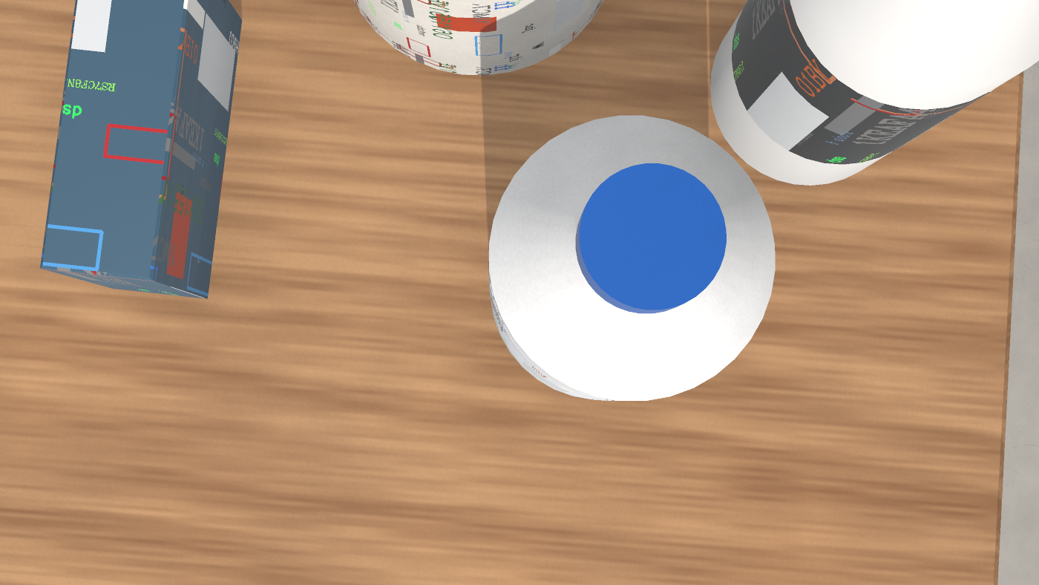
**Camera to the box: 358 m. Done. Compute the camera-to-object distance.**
That 358 m doesn't fit this picture. I'd estimate 358 millimeters.

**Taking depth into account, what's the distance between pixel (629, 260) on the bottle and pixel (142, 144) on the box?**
142 millimeters.

